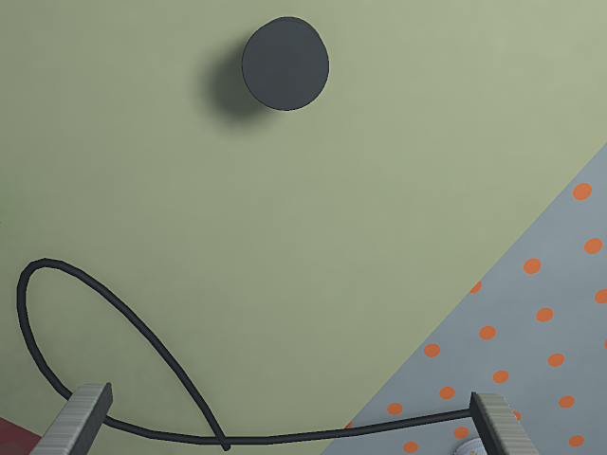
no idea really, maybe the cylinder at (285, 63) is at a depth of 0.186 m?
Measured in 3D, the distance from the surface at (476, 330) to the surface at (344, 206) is 0.152 m.
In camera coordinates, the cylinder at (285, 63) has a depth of 0.283 m.
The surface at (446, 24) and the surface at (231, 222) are 0.195 m apart.
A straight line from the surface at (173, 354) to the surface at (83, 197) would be 0.143 m long.
